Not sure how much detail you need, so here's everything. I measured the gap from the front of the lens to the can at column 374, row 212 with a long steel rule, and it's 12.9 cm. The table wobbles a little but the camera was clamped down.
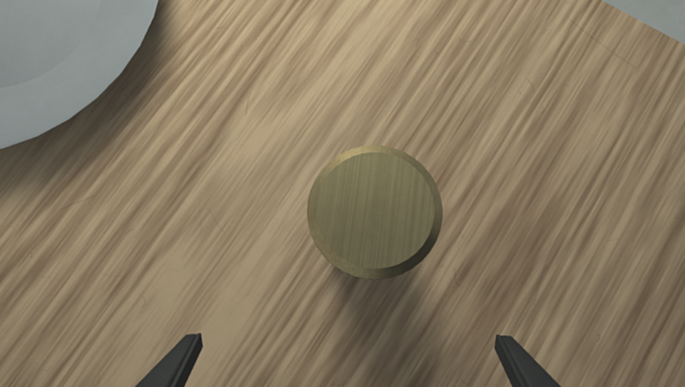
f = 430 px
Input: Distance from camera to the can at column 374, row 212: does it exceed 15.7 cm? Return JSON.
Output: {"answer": false}
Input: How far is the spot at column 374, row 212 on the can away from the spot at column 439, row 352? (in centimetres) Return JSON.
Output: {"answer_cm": 12.5}
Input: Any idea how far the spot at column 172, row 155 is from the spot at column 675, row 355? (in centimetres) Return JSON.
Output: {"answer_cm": 28.2}
